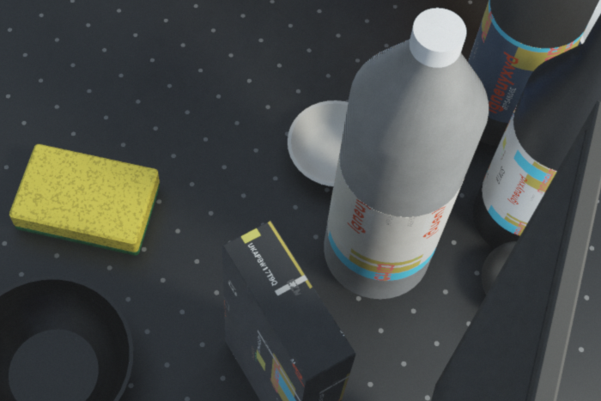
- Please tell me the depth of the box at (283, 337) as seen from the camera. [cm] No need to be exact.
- approx. 65cm
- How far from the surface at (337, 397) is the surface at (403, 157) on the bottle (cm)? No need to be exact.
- approx. 18cm
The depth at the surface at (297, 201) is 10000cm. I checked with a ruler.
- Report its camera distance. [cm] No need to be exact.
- About 90cm, going by the photo. Is 10000cm a typo?
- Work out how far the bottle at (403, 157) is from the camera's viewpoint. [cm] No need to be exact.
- approx. 65cm
